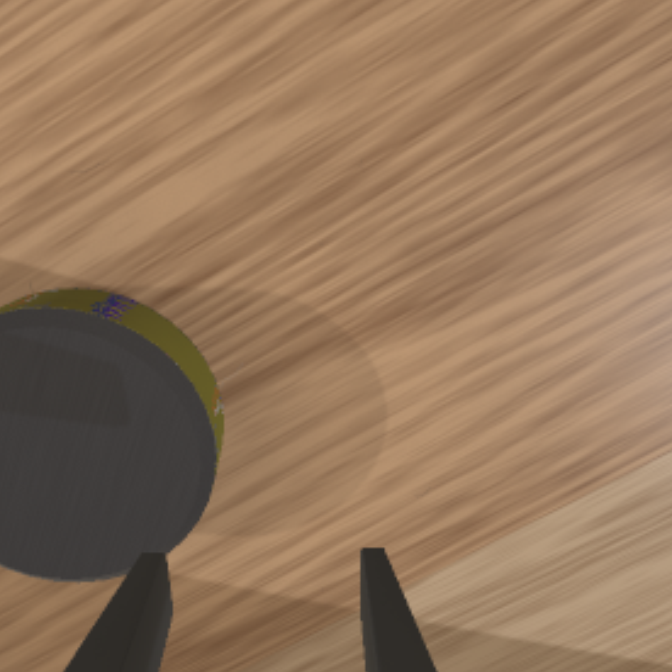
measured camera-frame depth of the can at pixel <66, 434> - 0.176m.
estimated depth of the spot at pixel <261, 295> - 0.206m.
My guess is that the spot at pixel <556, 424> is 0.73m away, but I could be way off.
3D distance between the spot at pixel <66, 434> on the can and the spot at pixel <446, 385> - 0.119m.
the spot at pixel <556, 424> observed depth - 0.226m.
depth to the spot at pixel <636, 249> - 0.212m.
